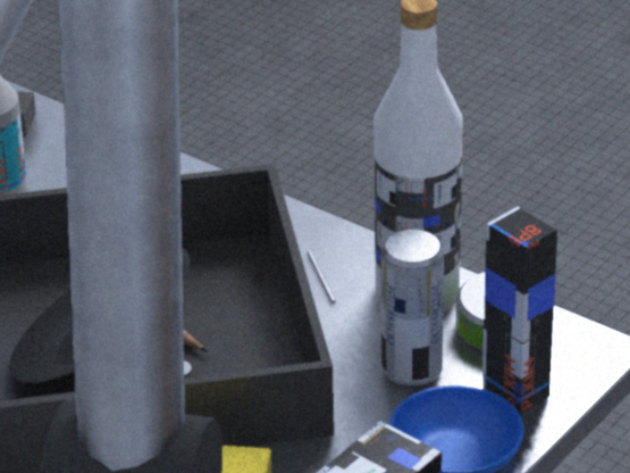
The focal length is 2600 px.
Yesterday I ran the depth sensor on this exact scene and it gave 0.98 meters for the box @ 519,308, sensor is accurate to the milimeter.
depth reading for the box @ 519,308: 0.98 meters
